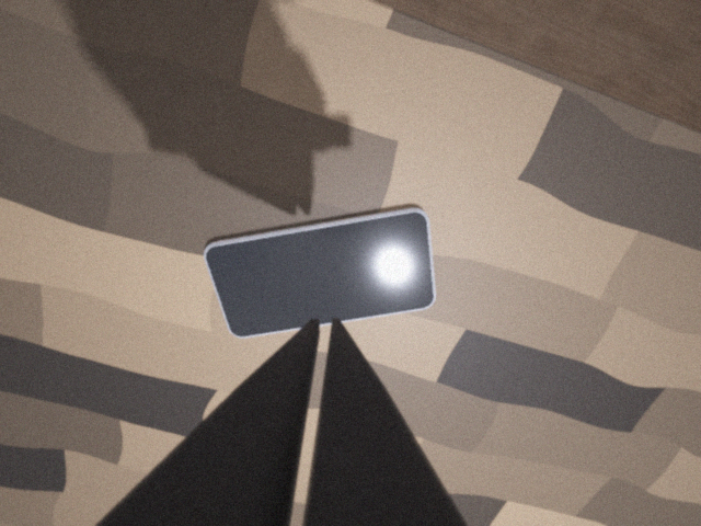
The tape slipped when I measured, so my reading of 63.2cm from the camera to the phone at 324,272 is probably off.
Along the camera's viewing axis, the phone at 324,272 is 19.4cm out.
